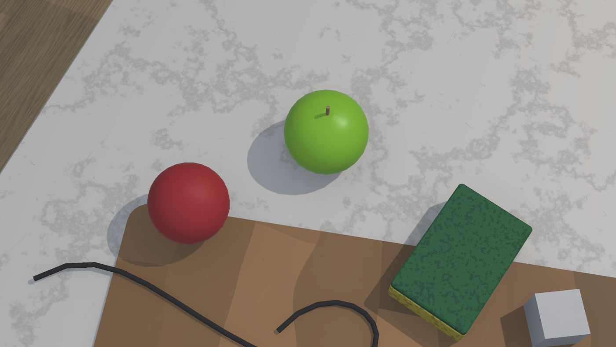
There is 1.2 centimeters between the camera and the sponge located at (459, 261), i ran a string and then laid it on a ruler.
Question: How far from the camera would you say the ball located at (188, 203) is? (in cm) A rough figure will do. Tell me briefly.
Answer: 54 centimeters or so.

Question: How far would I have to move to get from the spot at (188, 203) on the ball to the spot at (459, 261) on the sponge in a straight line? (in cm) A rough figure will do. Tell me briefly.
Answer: I get 19 centimeters.

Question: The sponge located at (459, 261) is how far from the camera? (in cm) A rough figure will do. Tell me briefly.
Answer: It looks closer to 56 centimeters, so I'd double-check that 1.2 centimeters.

